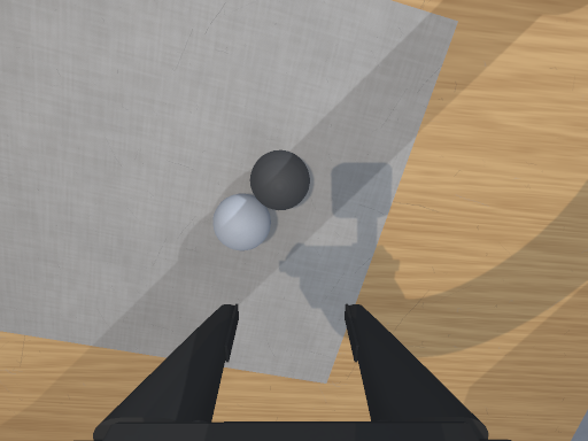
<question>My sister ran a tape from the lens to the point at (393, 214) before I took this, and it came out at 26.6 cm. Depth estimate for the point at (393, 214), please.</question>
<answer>26.6 cm</answer>
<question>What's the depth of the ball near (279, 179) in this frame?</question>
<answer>about 20.8 cm</answer>
